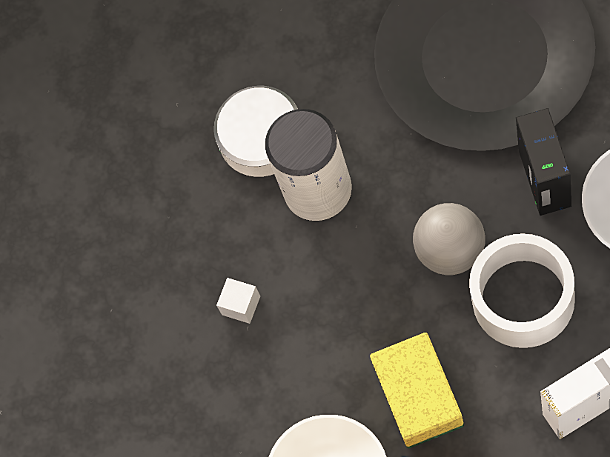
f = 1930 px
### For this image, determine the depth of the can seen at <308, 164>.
1.74 metres.

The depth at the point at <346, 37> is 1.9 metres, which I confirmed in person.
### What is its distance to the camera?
1.9 metres.

